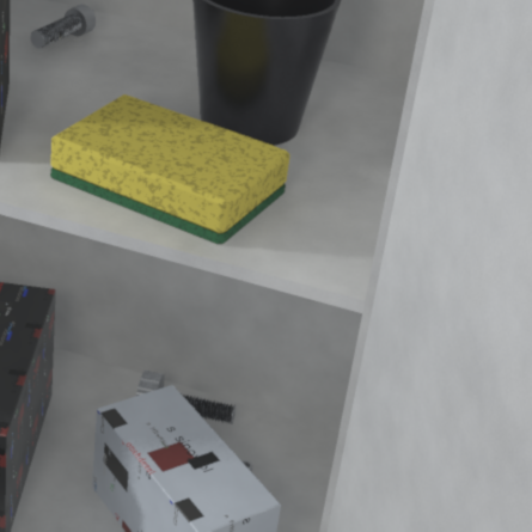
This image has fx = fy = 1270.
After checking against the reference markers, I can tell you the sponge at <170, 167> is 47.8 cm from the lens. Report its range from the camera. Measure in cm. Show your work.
Distance = 47.8 cm (given)
Answer: 47.8 cm
